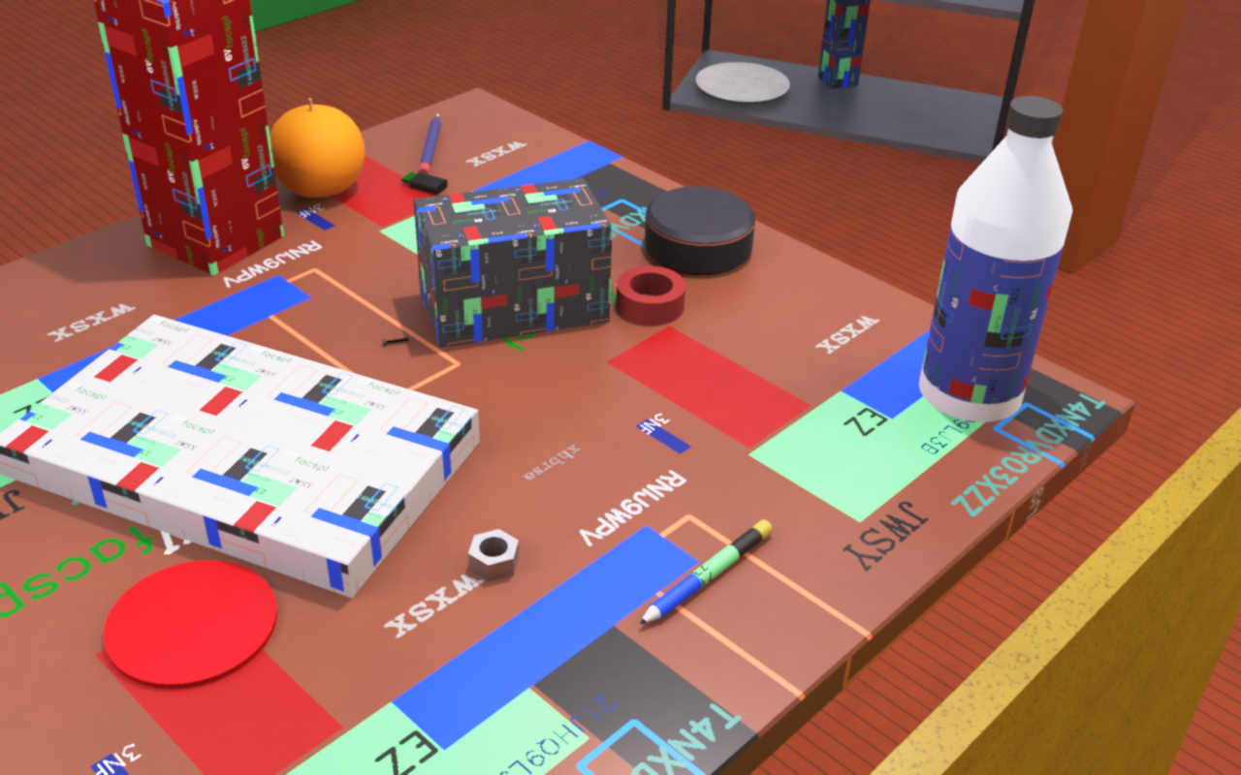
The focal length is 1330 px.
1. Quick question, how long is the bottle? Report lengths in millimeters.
215 mm
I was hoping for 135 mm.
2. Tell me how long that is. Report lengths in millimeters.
215 mm
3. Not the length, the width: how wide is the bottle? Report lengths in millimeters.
67 mm
